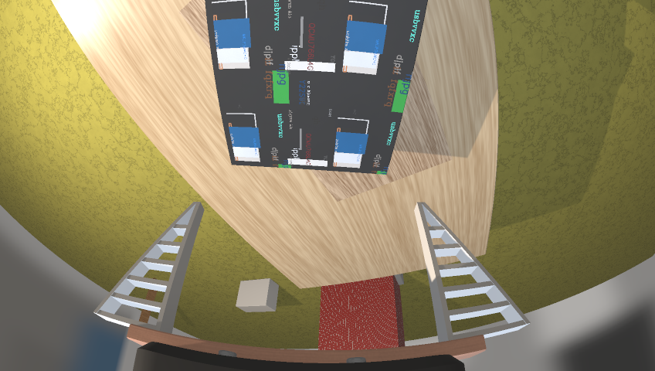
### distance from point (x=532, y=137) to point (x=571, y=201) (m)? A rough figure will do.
0.81m

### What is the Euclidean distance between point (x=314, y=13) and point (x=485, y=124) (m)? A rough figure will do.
0.3m

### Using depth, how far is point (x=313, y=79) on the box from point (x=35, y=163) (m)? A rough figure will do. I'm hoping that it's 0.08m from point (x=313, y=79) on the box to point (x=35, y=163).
2.42m

